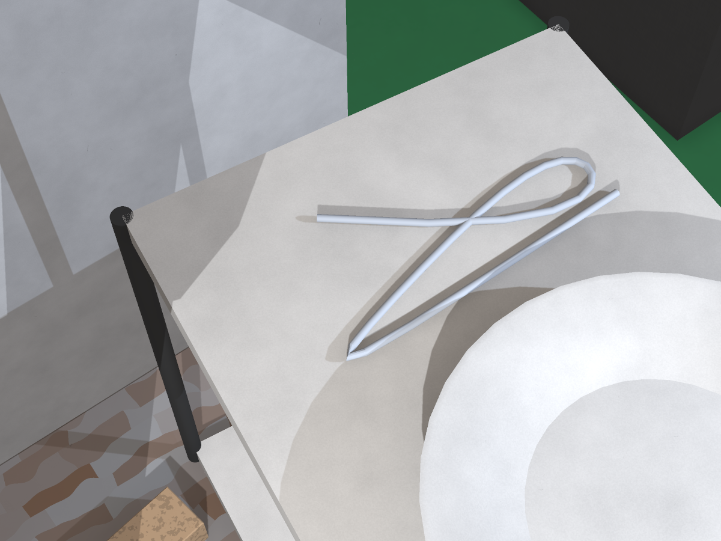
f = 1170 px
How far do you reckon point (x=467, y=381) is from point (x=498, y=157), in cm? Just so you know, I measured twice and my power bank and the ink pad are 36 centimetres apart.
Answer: 14.5
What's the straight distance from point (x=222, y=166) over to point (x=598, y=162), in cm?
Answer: 67.8
